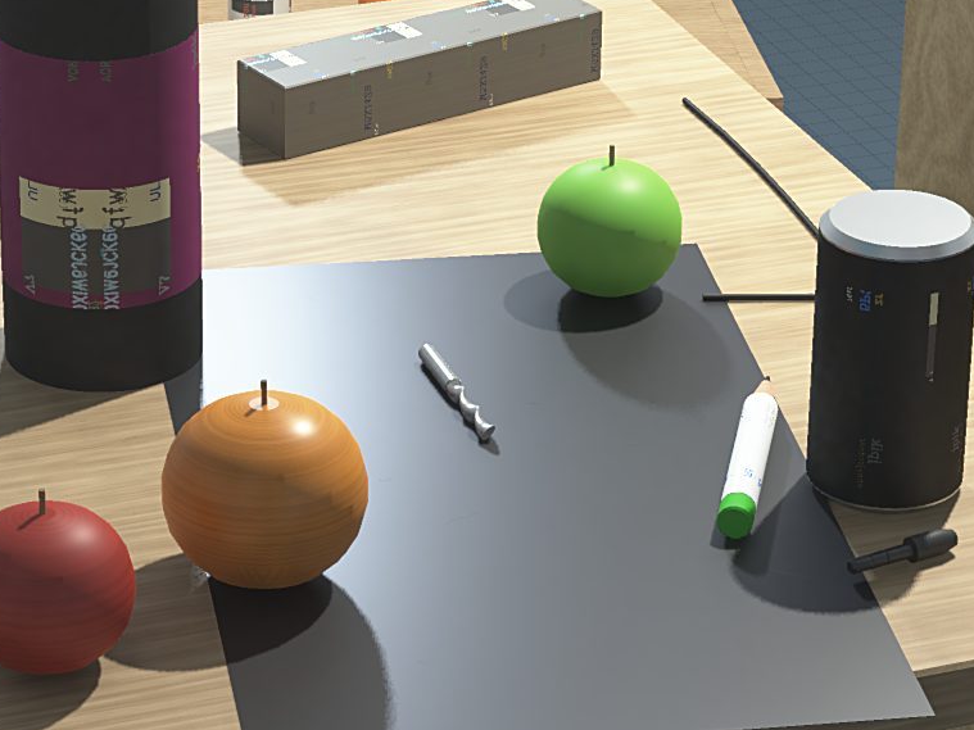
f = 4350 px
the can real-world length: 13 centimetres
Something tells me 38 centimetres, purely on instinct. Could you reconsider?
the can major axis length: 13 centimetres
